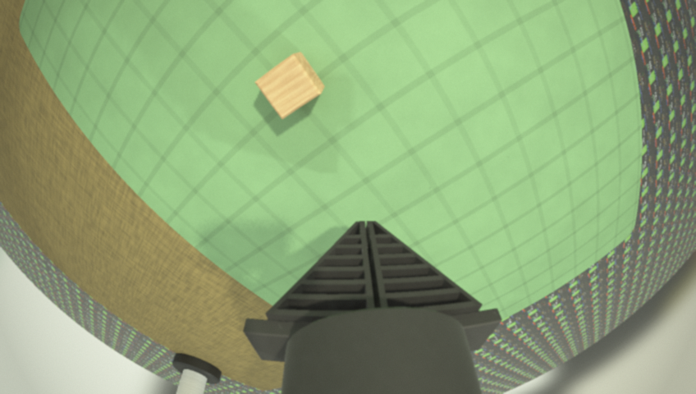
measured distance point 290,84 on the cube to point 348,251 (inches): 3
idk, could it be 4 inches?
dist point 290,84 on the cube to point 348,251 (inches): 3
